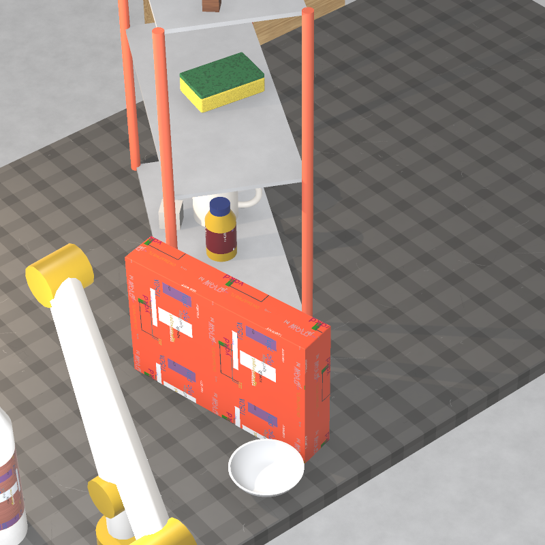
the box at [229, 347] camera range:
2.27 m
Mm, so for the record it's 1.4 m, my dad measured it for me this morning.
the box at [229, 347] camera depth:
1.4 m
